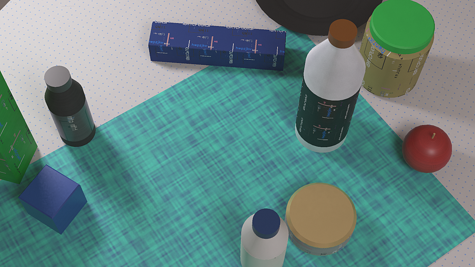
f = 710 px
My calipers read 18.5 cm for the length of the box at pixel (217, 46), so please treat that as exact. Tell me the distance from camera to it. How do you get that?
True span = 18.5 cm (as stated)
Opposite edges: (149, 40), (284, 51)
Span in the image = √((284 − 149)² + (51 − 40)²) = 135 px
Distance = focal length × true span / span in the image = 710 × 18.5 / 135 = 97.3 cm
